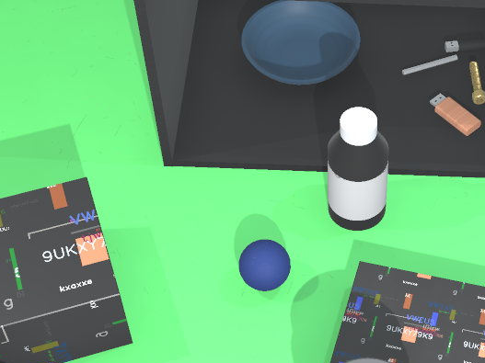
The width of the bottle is 4.9 centimetres.
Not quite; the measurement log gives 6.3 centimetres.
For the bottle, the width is 6.3 centimetres.
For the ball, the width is 5.4 centimetres.
